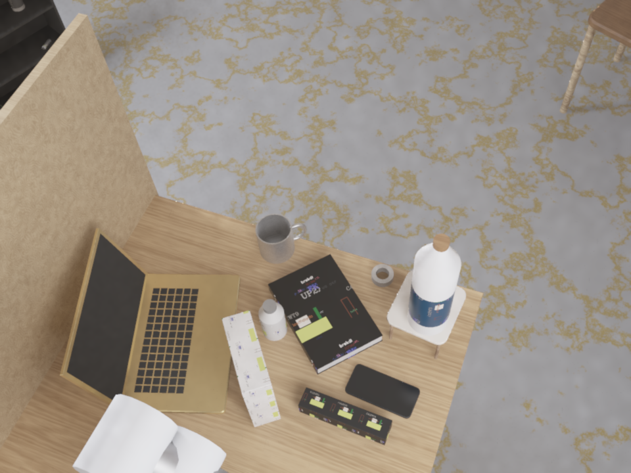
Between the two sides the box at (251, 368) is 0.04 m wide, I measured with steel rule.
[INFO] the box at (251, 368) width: 0.04 m
